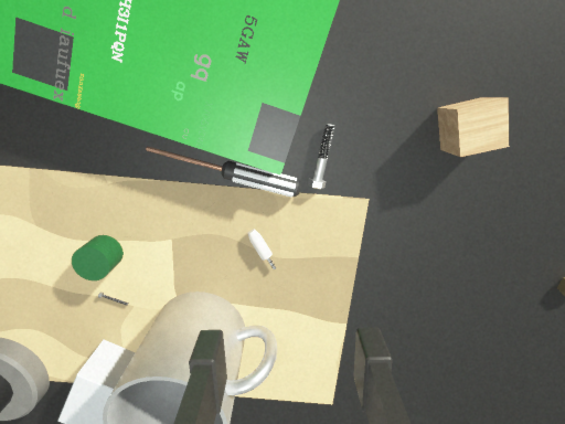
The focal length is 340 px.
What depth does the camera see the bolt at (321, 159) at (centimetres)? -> 26 cm, roughly.
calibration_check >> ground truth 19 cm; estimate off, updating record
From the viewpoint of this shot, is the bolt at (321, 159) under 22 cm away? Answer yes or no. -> yes
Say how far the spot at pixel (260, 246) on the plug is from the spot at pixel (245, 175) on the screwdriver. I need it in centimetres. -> 5 cm
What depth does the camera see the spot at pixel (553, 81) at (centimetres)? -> The camera is 18 cm from the spot at pixel (553, 81).
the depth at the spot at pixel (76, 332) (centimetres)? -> The camera is 24 cm from the spot at pixel (76, 332).
